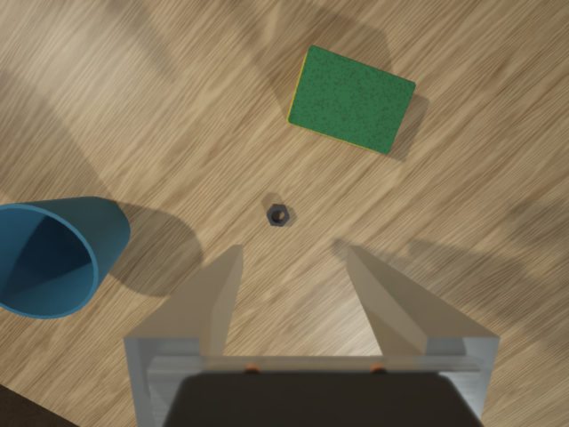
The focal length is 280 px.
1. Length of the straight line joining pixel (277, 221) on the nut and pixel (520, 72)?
approximately 24.9 centimeters
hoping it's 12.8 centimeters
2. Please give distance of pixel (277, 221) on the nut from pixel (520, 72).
approximately 24.9 centimeters
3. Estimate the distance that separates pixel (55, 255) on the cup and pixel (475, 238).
approximately 40.4 centimeters
